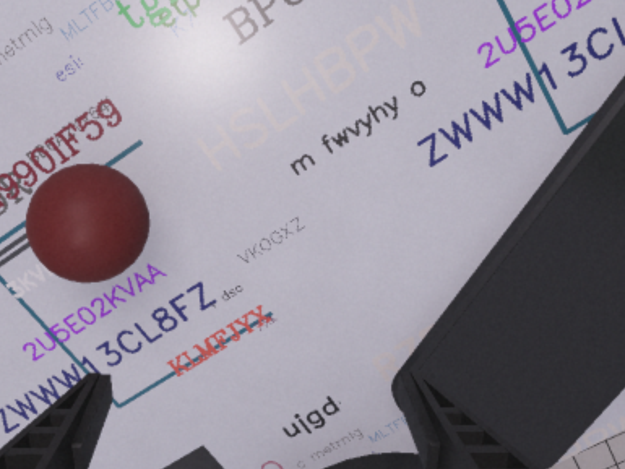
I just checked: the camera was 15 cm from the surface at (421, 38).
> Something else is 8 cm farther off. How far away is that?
Going by the figure you gave, it's 23 cm.
